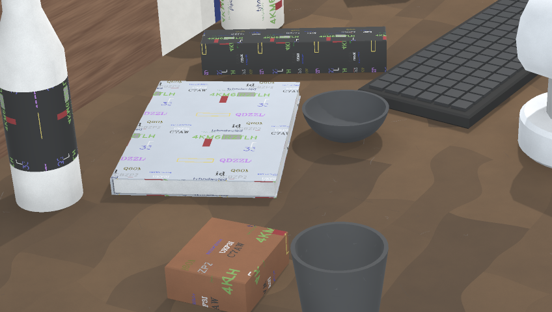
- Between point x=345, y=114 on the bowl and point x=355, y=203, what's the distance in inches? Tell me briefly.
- Straight-line distance, point x=345, y=114 on the bowl to point x=355, y=203: 6.5 inches.
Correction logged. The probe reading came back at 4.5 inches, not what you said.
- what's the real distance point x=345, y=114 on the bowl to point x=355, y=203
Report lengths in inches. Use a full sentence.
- Between point x=345, y=114 on the bowl and point x=355, y=203, the distance is 4.5 inches.
